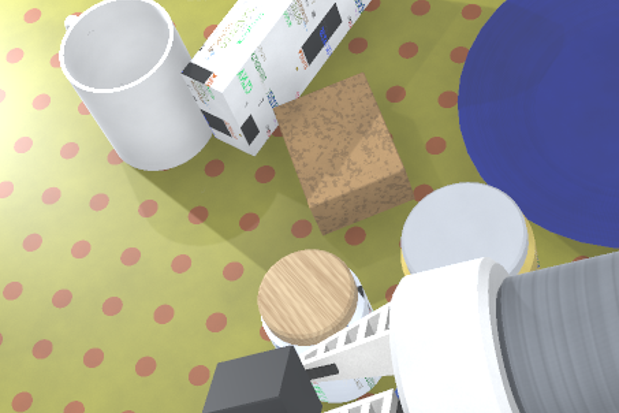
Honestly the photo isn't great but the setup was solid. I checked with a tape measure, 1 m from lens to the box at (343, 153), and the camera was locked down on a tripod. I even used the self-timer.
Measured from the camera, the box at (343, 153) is 1 m away.
